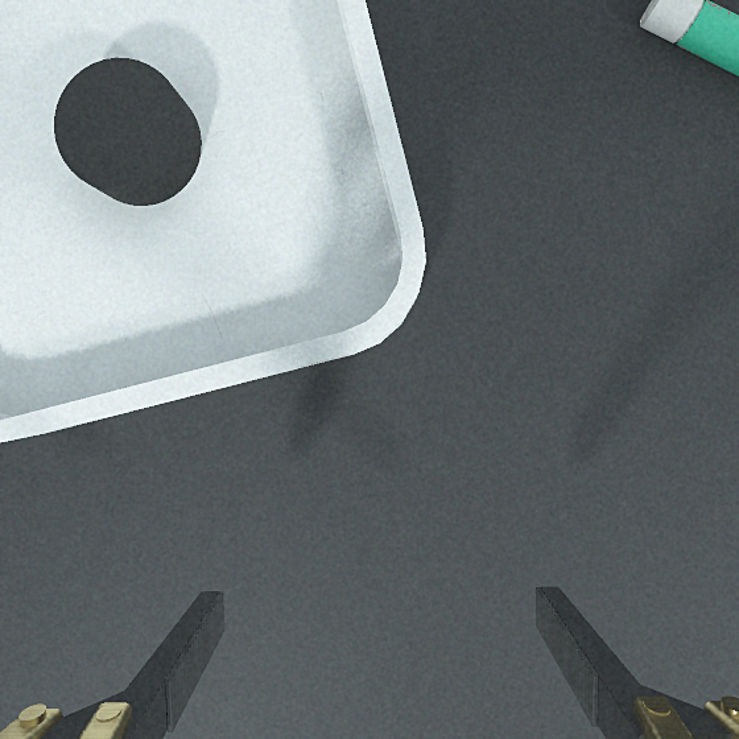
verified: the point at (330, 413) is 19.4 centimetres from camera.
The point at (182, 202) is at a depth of 19.2 centimetres.
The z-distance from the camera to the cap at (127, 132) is 17.5 centimetres.
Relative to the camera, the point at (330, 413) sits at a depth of 19.4 centimetres.
